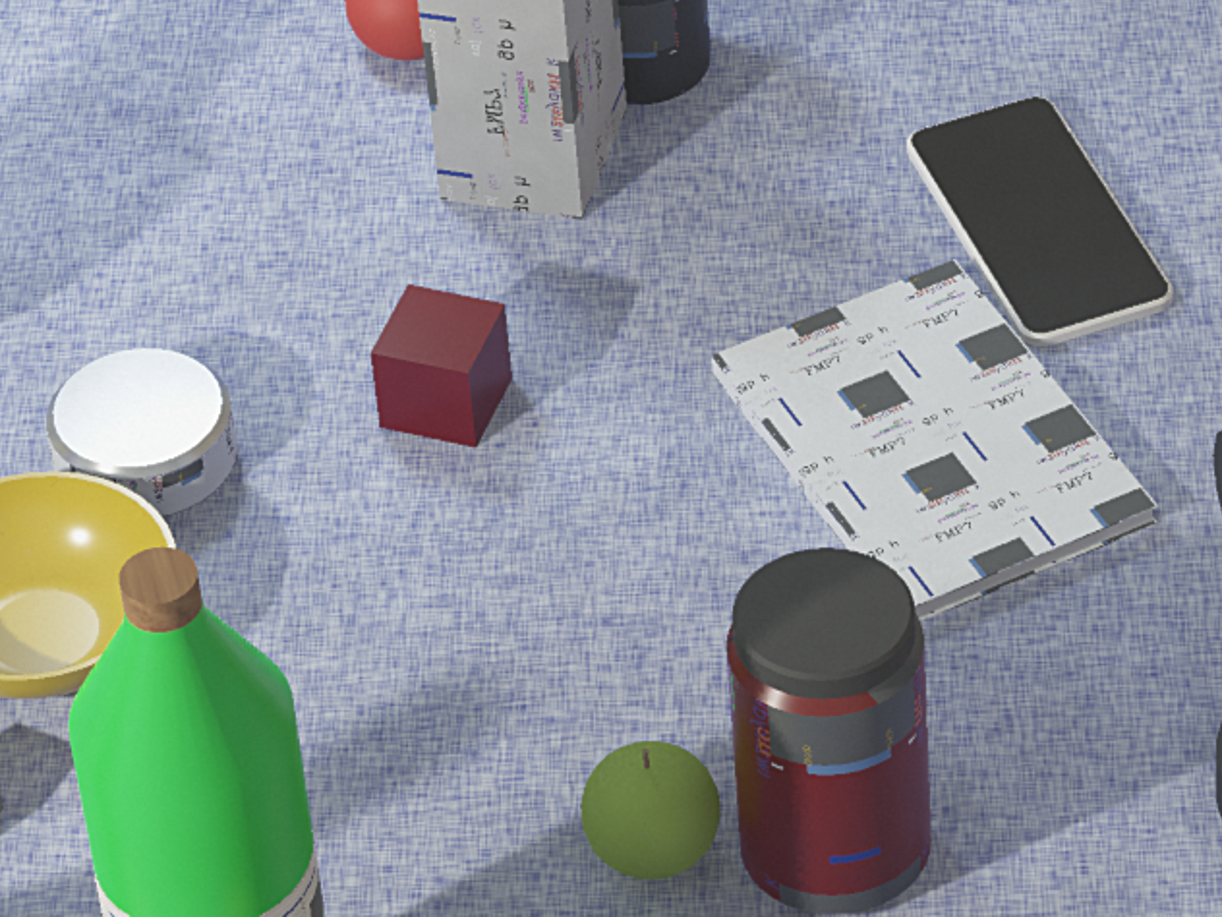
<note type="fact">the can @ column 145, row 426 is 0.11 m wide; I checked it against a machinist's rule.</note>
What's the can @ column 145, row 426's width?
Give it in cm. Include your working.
True size = 11.0 cm (as stated)
So the width is 11.0 cm.
